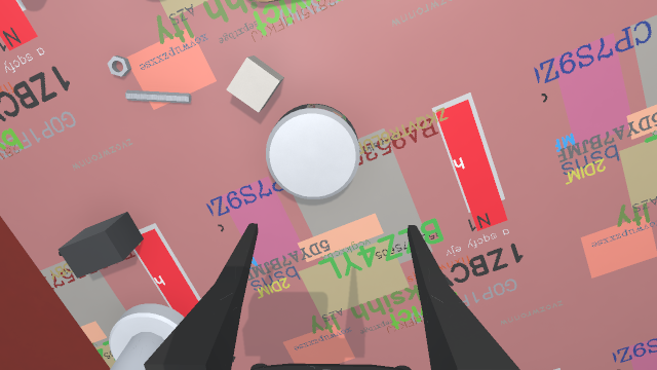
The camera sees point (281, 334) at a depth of 0.496 m.
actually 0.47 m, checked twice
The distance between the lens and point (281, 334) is 0.47 m.
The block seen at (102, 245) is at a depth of 0.39 m.
